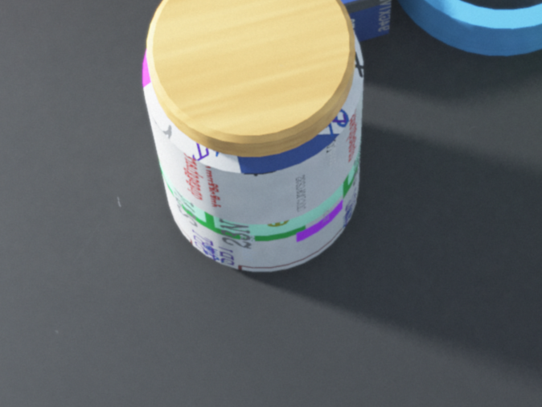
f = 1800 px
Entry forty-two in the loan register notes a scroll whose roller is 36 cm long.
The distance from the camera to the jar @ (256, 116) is 57.8 cm.
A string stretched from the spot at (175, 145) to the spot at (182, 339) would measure 11 cm.
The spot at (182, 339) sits 68.1 cm from the camera.
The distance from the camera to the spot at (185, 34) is 58.9 cm.
